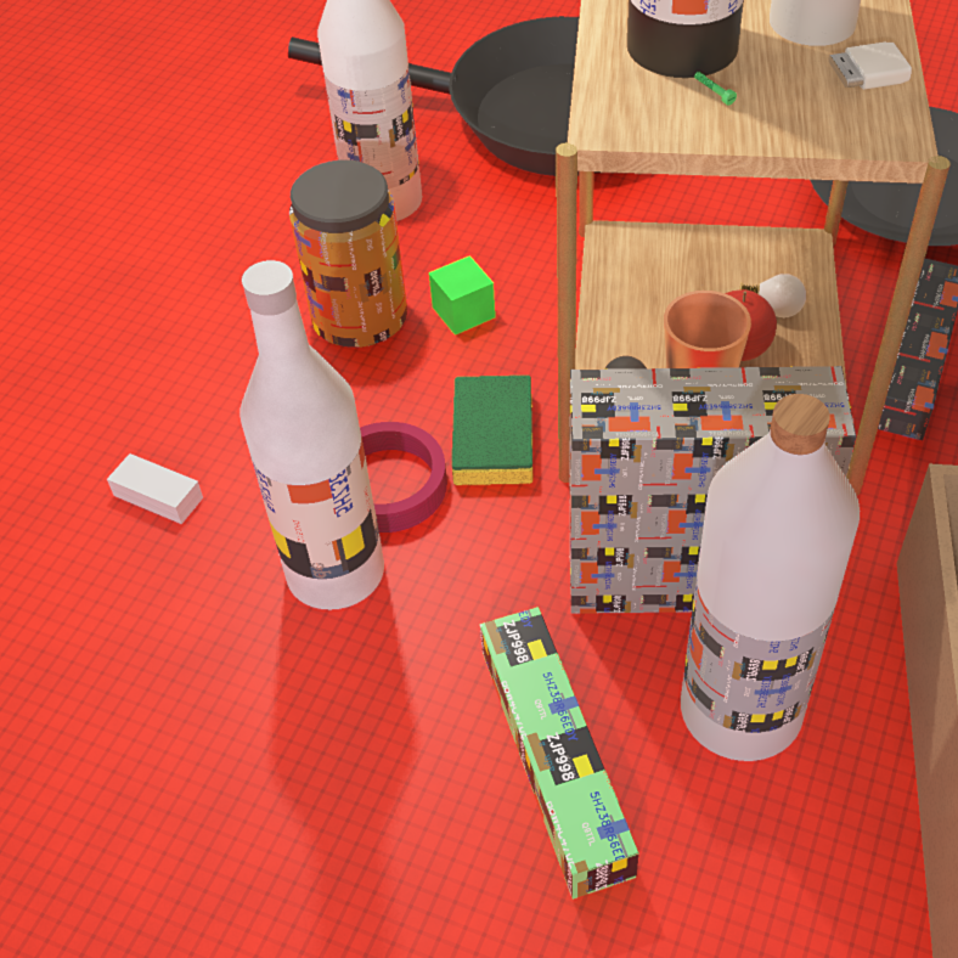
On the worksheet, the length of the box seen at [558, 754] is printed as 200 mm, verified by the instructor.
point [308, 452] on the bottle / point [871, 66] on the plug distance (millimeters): 445
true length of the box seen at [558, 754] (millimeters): 200
